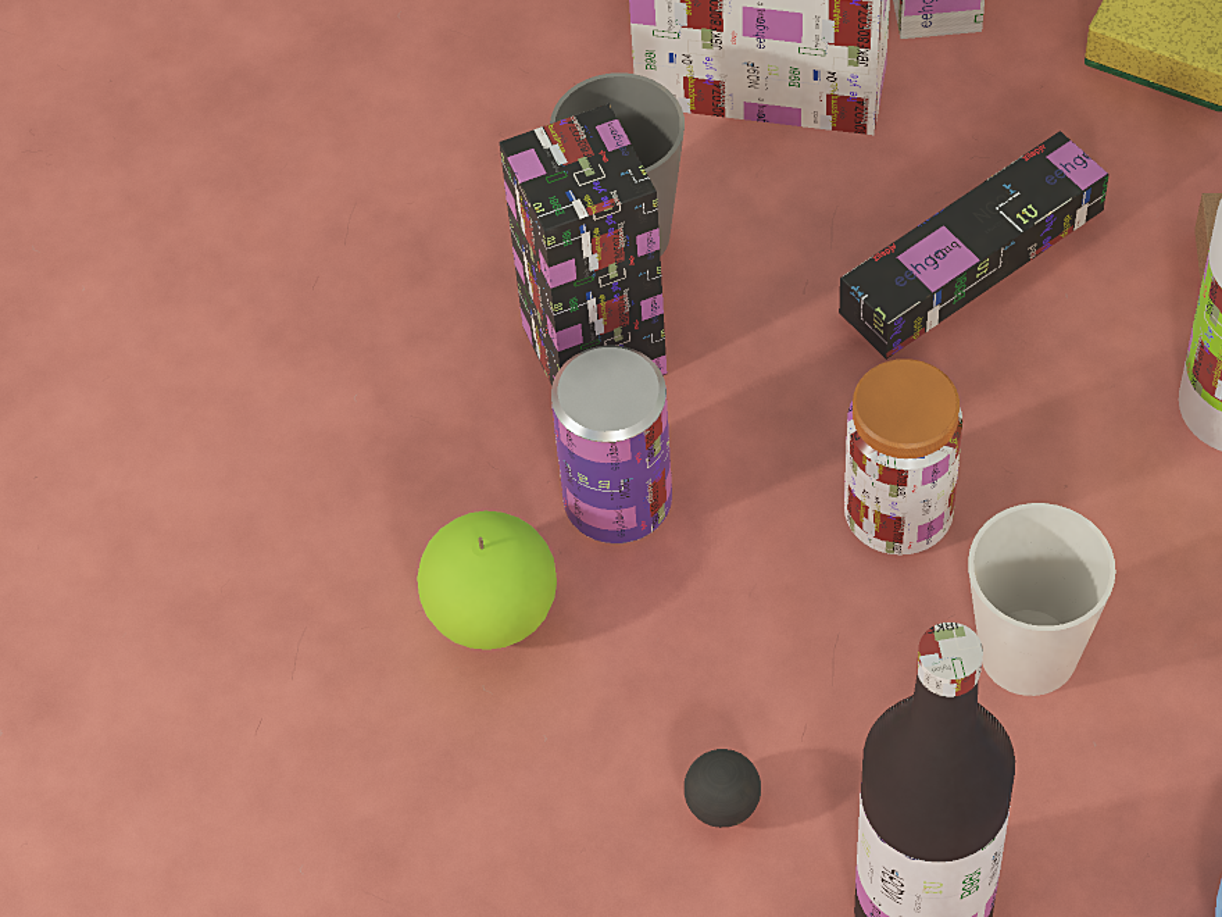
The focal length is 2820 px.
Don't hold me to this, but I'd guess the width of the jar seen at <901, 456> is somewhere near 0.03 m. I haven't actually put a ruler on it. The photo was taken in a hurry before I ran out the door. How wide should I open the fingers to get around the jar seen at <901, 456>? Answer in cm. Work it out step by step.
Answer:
Depth ≈ 161.3 cm
Opposite edges: (845, 453), (958, 459)
Apparent size = sqrt((958 - 845)^2 + (459 - 453)^2) = 113 px
Real size = depth * apparent size / focal length = 161.3 * 113 / 2820 = 6.5 cm
